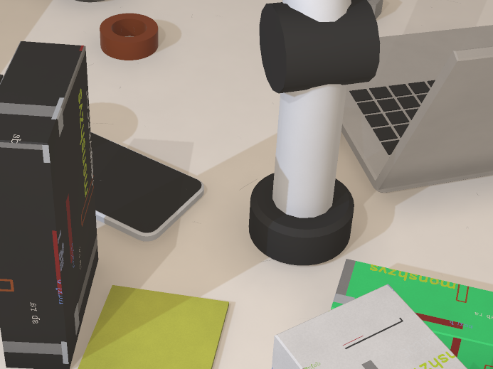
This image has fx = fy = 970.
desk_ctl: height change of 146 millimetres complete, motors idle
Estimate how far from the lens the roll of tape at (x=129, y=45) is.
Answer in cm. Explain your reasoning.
Physical size ~ 5.1 cm
Endpoints: (100, 36), (157, 36)
Apparent size = 157 - 100 = 57 px
Depth = focal length * physical size / apparent size = 970 * 5.1 / 57 = 86.8 cm
